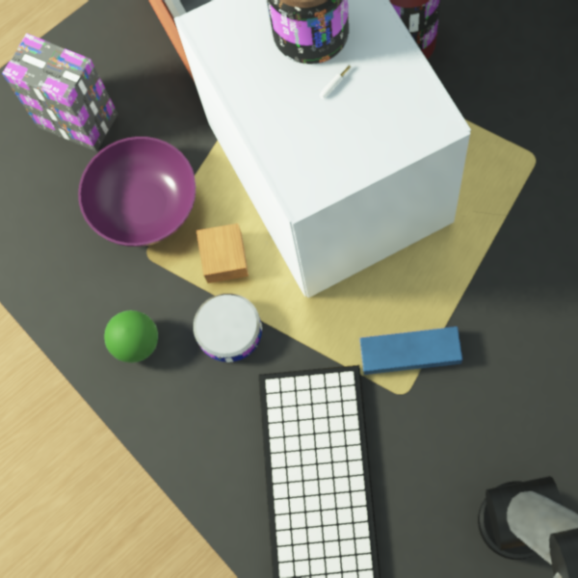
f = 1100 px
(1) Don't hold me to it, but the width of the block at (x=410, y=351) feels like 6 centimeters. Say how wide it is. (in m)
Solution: ~0.05 m
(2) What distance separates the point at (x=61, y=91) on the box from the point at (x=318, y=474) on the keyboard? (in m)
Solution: ~0.57 m
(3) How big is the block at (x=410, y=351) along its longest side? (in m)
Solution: ~0.13 m
